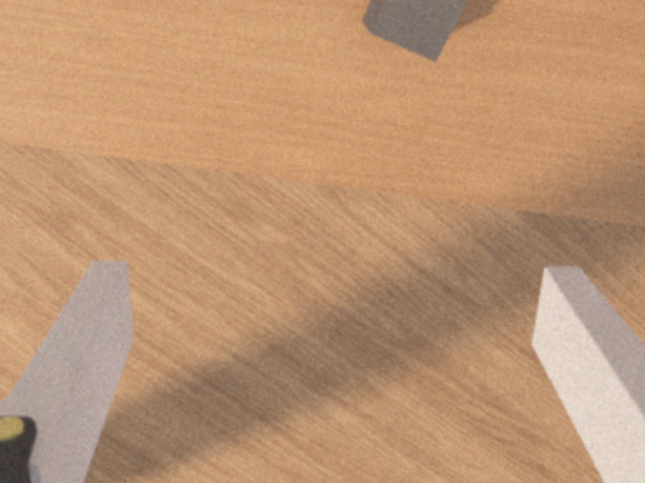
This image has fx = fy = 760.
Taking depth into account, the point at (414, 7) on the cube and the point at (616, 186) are 155 millimeters apart.
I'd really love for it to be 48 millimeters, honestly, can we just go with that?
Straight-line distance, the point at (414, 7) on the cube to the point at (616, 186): 155 millimeters.
